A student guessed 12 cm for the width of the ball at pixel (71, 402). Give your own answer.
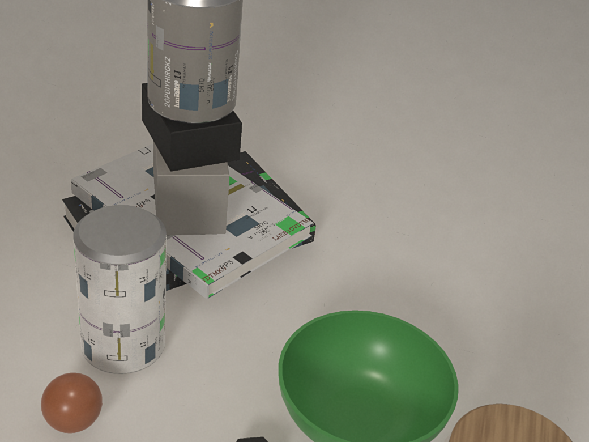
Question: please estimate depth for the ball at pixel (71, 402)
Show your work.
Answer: Real size: about 4.2 cm
Opposite edges: (48, 383), (94, 421)
Size in the image = sqrt((94 - 48)^2 + (421 - 383)^2) = 60 px
Focal length: about 880 px
Depth = focal length * real size / size in the image = 880 * 4.2 / 60 = 61.6 cm
